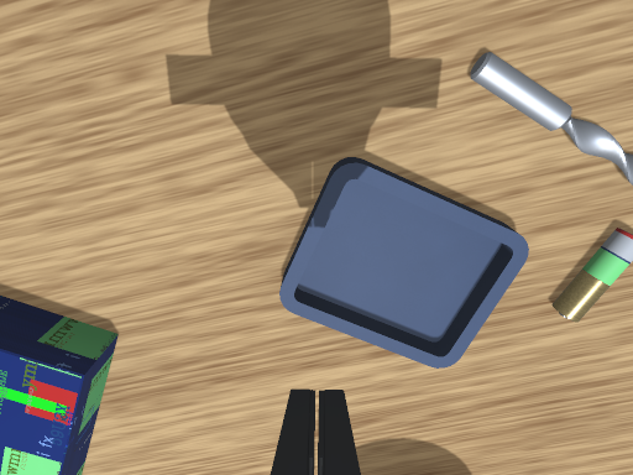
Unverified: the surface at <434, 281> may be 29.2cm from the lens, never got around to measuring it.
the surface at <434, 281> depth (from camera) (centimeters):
21.3
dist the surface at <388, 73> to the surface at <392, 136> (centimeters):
2.8
